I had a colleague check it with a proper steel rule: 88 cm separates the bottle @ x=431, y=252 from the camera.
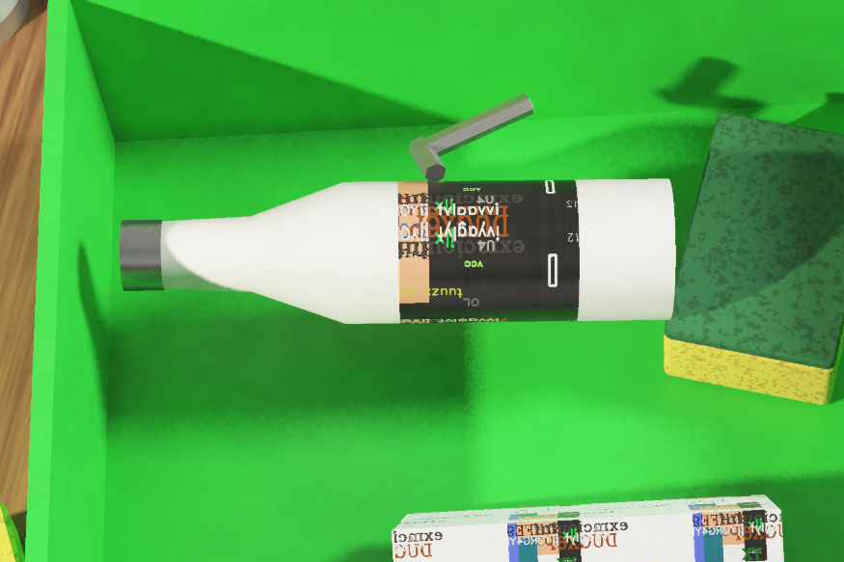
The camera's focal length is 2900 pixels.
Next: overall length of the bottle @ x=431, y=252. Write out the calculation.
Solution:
Distance: about 88.0 cm, as given
Endpoints: (119, 255), (674, 248)
Span in the image = sqrt((674 - 119)^2 + (255 - 248)^2) = 555 px
Real span = distance * span in the image / focal length = 88.0 * 555 / 2900 = 16.8 cm
